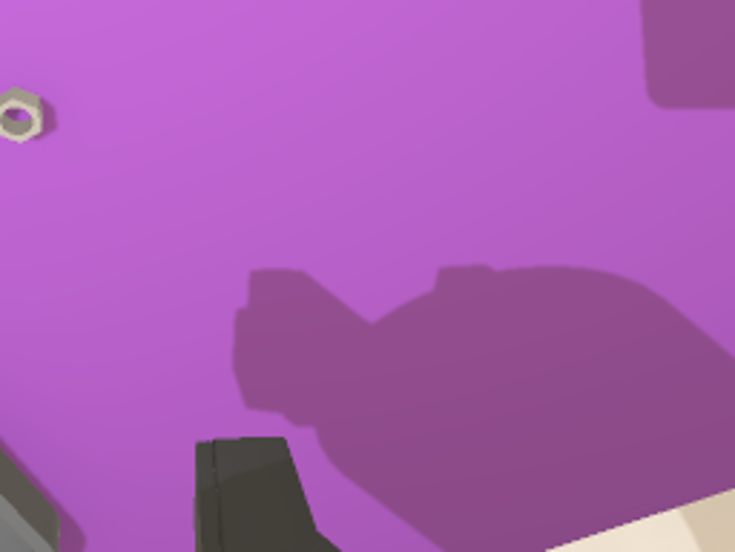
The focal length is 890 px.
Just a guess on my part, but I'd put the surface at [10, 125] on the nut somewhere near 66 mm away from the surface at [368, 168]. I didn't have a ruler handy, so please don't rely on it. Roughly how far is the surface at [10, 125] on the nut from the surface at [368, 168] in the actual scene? That's roughly 81 mm.
